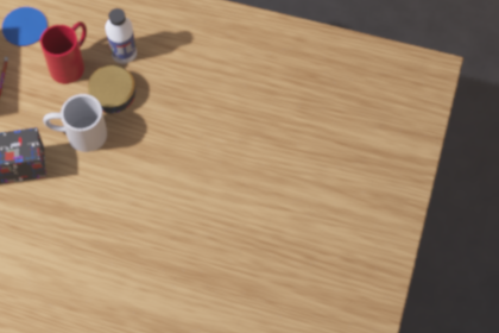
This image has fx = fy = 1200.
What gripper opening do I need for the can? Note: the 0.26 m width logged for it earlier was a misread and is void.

0.08 m

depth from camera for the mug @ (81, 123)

2.16 m

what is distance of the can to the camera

2.16 m

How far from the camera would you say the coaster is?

2.26 m

